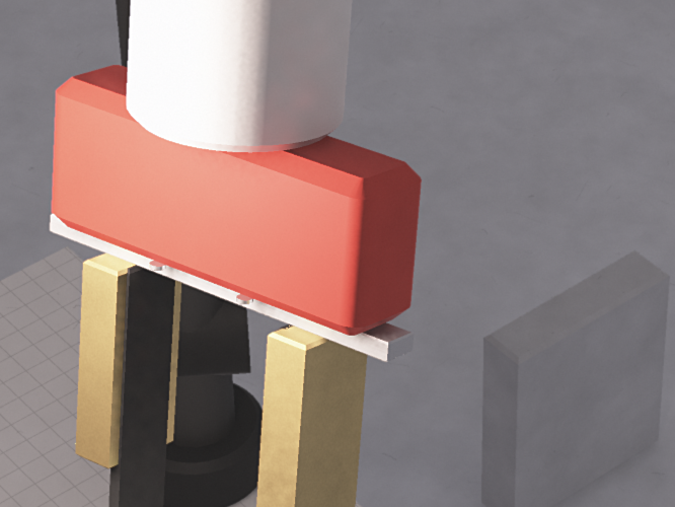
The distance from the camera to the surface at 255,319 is 2.83 m.
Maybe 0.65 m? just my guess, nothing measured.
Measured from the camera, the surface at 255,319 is 2.83 m away.
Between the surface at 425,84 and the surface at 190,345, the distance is 1.73 m.
